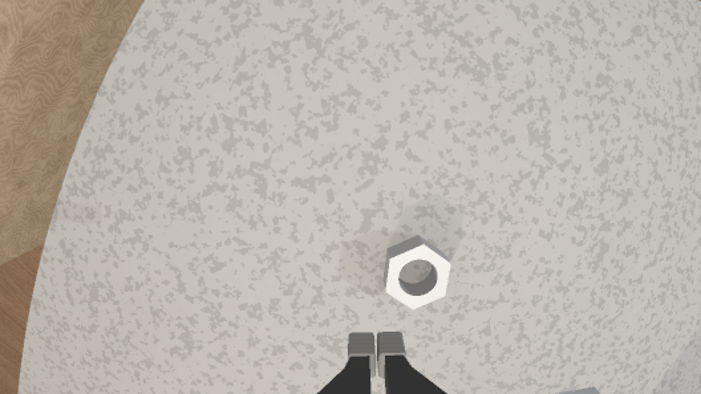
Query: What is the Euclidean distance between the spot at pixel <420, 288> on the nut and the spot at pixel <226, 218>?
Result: About 13.5 centimetres apart.
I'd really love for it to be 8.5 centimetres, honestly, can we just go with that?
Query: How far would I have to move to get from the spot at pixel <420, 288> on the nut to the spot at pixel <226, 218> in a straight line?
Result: Roughly 13.5 centimetres.
